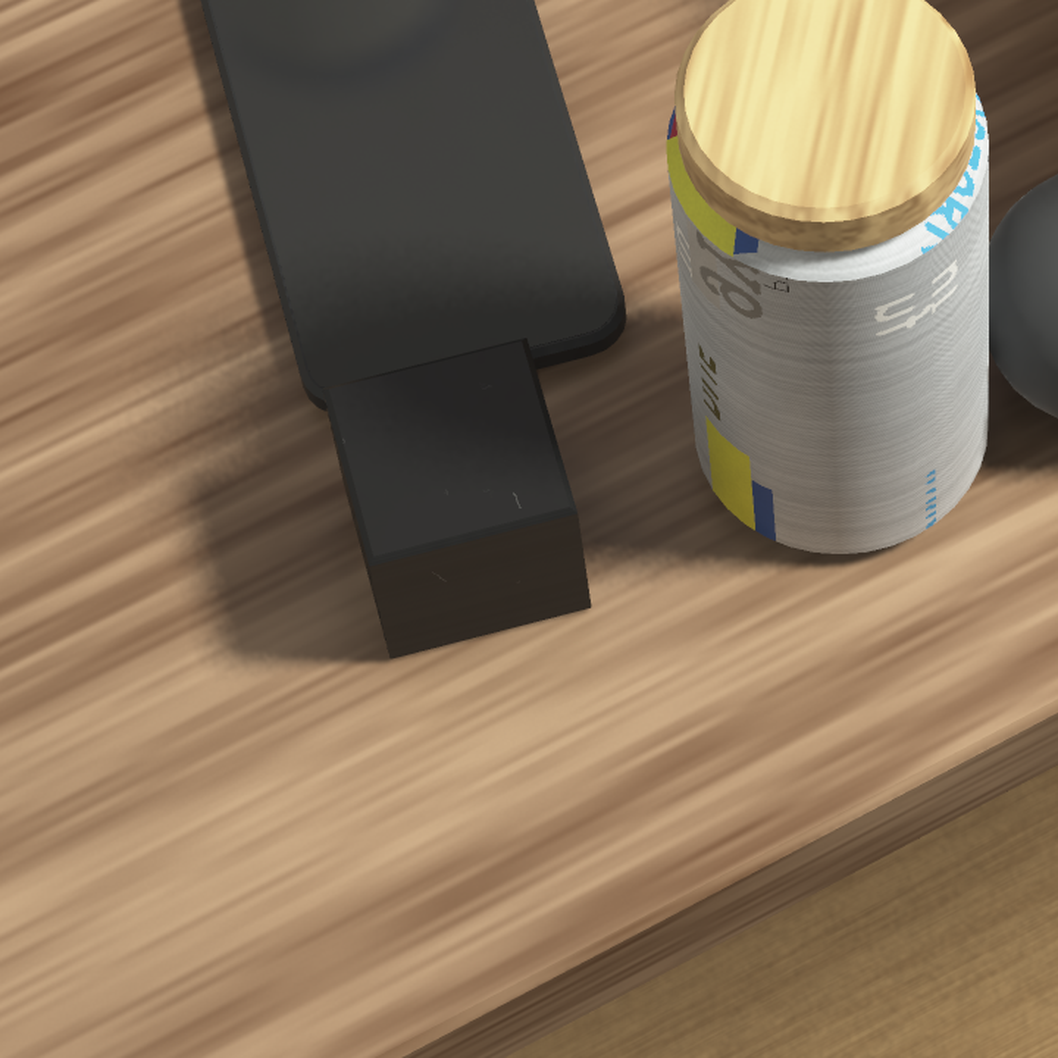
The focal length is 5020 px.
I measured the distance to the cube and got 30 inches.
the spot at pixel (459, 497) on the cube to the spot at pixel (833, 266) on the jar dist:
3 inches.
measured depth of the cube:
30 inches.
